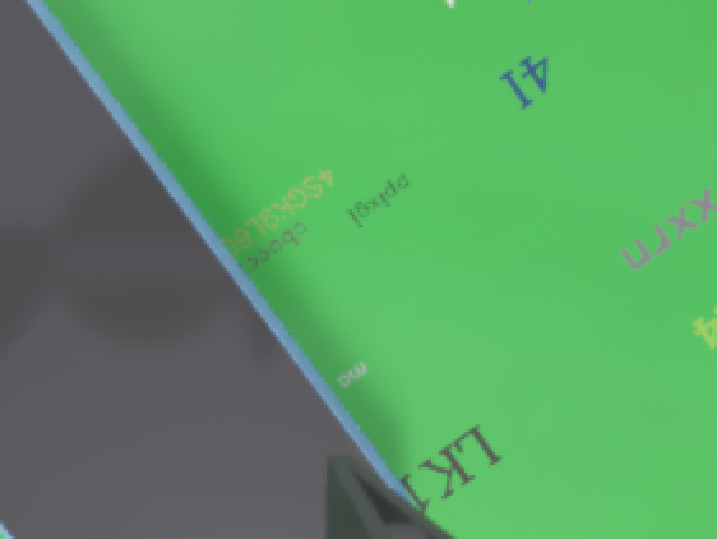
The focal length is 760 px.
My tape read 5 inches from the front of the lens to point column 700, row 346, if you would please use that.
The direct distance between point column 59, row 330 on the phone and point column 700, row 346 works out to 4 inches.
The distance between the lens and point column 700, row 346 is 5 inches.
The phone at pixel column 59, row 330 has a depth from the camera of 4 inches.
